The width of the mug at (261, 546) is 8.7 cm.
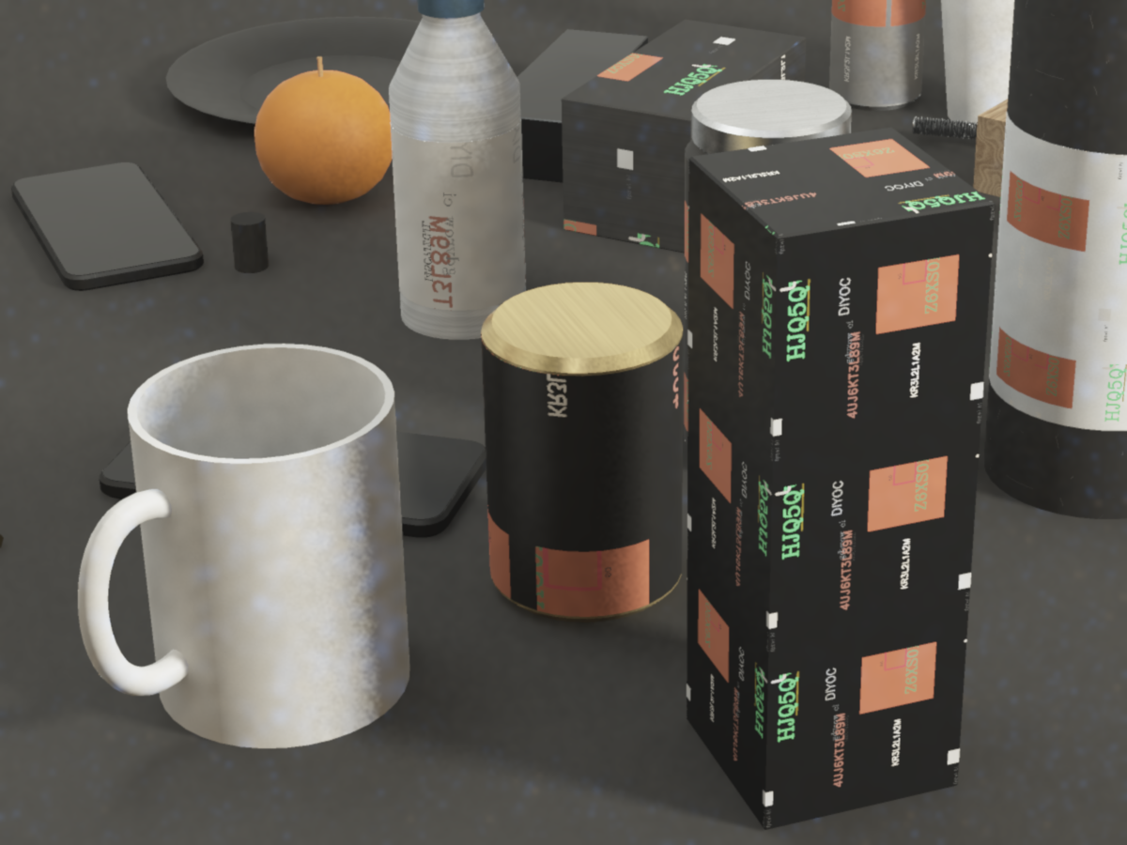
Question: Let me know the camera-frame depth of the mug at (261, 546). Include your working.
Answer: Real size ≈ 8.7 cm (given)
Opposite edges: (83, 557), (402, 538)
Size in the image = √((402 − 83)² + (557 − 538)²) = 320 px
Focal length ≈ 2460 px
Distance = focal length × real size ÷ size in the image = 2460 × 8.7 ÷ 320 = 66.9 cm
